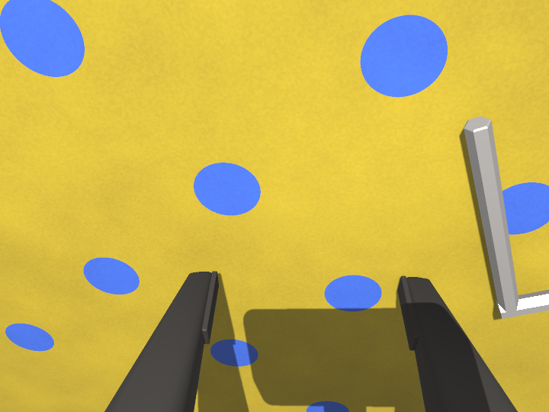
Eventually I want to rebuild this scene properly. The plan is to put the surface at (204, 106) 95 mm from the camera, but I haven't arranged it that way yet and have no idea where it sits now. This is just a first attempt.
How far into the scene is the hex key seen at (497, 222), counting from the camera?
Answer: ~115 mm.
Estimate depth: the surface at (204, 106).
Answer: ~106 mm.
